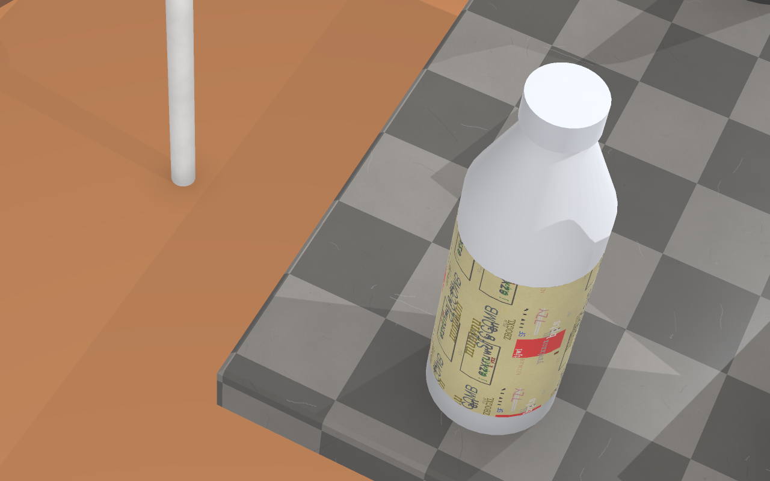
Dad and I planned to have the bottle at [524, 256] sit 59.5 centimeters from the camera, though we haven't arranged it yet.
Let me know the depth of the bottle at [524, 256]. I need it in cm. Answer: 56.3 centimeters
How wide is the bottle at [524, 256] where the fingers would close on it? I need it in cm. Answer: 5.6 centimeters
